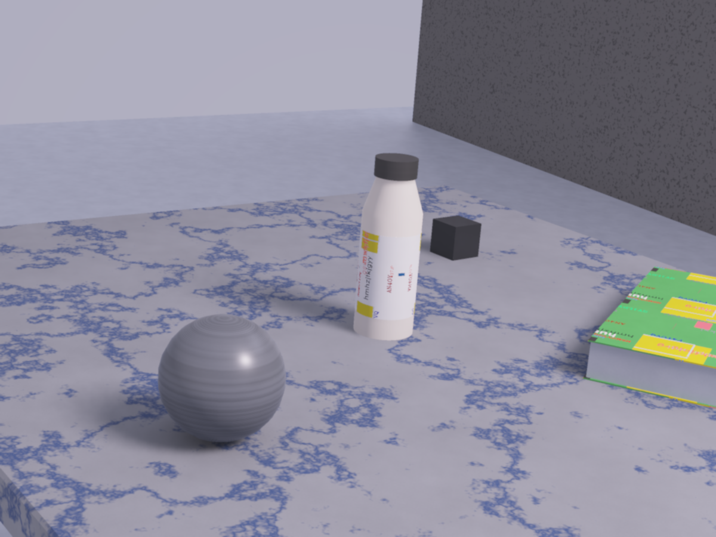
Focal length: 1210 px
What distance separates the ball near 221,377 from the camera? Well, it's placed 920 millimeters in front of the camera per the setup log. 920 millimeters.
